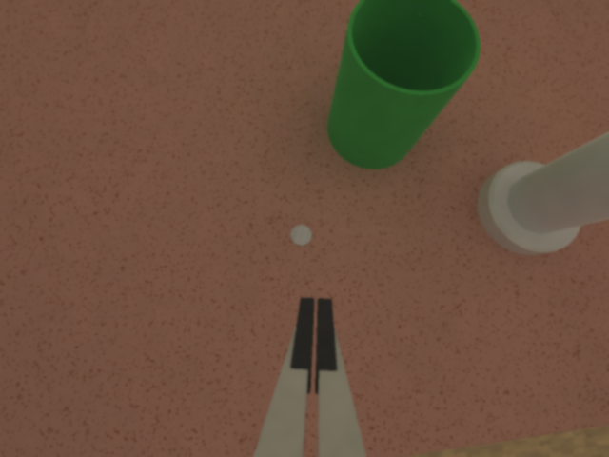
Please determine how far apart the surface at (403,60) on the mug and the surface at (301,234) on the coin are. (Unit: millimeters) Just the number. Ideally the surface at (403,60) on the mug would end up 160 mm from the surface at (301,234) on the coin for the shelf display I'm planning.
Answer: 183
